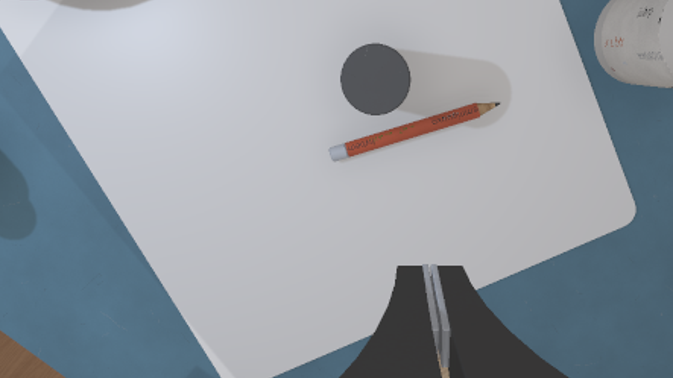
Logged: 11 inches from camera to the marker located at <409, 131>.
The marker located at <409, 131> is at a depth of 11 inches.
